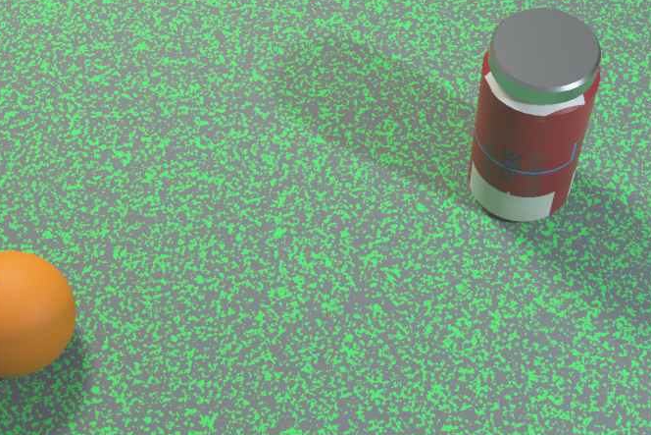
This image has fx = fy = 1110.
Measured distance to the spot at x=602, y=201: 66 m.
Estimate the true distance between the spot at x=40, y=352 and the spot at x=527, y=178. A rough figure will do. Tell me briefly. Somewhere around 0.32 m.
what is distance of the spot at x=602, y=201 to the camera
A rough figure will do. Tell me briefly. It looks closer to 0.75 m, so I'd double-check that 66 m.
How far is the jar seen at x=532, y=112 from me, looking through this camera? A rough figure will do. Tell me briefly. Maybe 0.65 m.
